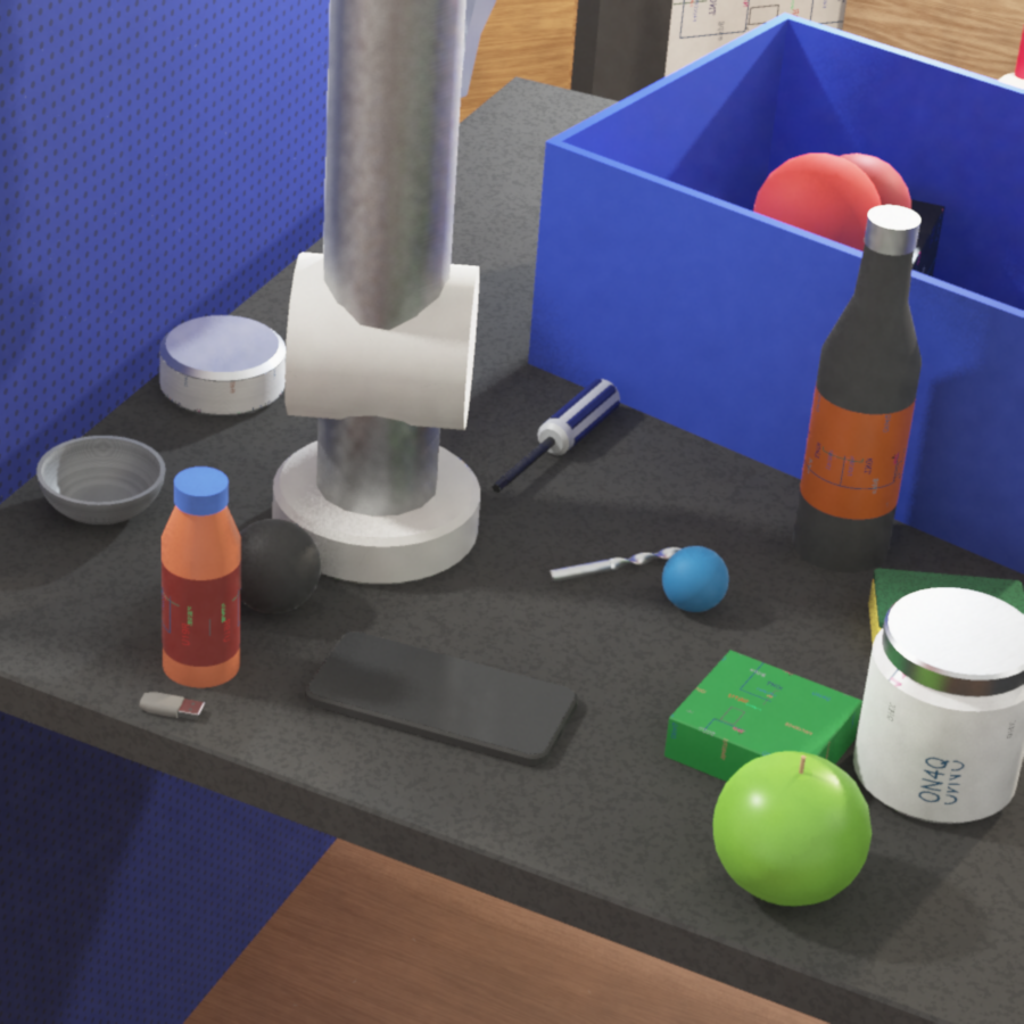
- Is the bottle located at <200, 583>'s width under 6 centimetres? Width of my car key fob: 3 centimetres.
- Yes.
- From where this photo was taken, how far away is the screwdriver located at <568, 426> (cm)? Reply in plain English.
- The screwdriver located at <568, 426> is at a depth of 170 centimetres.
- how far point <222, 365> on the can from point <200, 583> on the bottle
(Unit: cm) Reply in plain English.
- Point <222, 365> on the can and point <200, 583> on the bottle are 31 centimetres apart.
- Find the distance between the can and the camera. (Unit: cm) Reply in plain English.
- In camera coordinates, the can has a depth of 173 centimetres.
